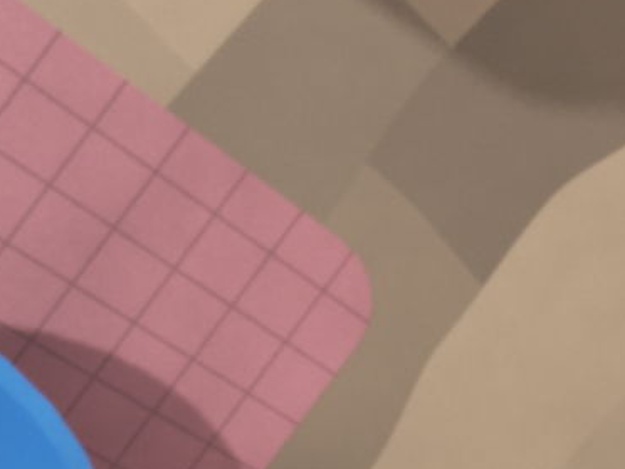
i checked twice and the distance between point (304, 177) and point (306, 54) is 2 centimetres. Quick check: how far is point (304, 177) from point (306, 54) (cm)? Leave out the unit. 2
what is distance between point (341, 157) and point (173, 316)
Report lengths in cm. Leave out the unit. 3.9
